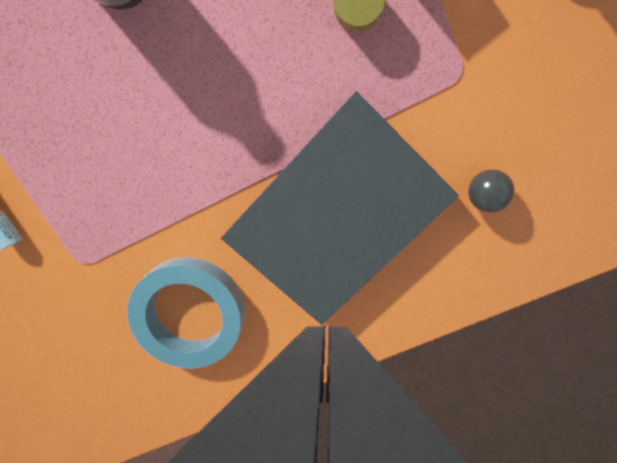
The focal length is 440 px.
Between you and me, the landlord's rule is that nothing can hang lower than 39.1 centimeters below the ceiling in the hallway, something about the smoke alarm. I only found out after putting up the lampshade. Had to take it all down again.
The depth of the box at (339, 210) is 39.1 centimeters.
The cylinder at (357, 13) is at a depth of 33.8 centimeters.
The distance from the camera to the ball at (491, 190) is 36.6 centimeters.
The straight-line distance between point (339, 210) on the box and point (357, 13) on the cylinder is 16 centimeters.
